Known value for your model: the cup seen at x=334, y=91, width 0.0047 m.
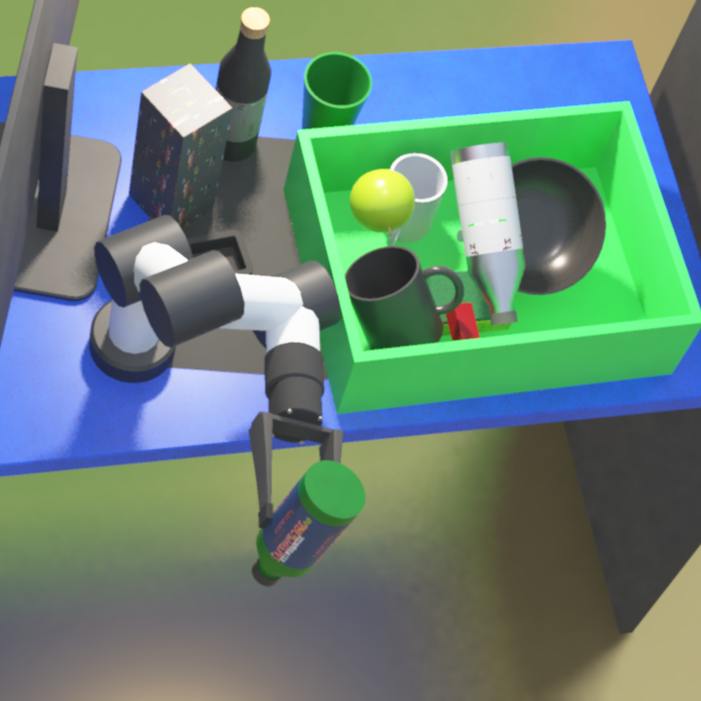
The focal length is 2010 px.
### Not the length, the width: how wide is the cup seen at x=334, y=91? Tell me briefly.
That 0.0047 m doesn't fit this picture. I'd estimate 0.08 m.

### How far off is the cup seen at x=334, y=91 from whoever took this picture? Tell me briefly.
Around 2.39 m.

